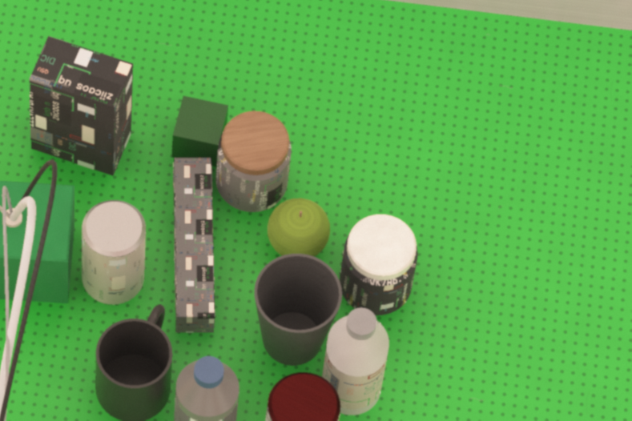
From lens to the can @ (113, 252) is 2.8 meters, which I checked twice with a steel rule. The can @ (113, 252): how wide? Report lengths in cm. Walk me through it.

Depth ≈ 280.0 cm (from the question)
Opposite edges: (82, 252), (144, 252)
Apparent span = 144 − 82 = 62 px
Focal length ≈ 3490 px
Real span = depth × apparent span ÷ focal length = 280.0 × 62 ÷ 3490 = 5.0 cm
